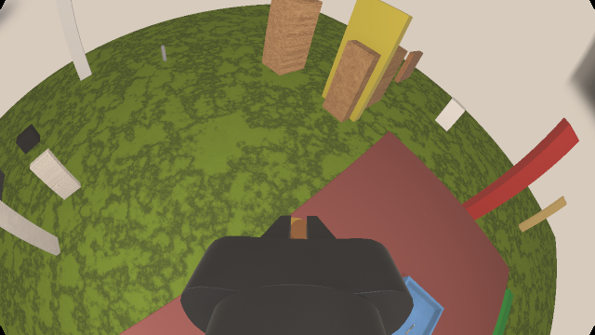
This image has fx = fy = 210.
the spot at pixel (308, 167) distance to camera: 1.495 m
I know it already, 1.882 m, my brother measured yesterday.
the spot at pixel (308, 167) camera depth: 1.882 m
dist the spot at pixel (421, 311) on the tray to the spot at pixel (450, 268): 0.207 m
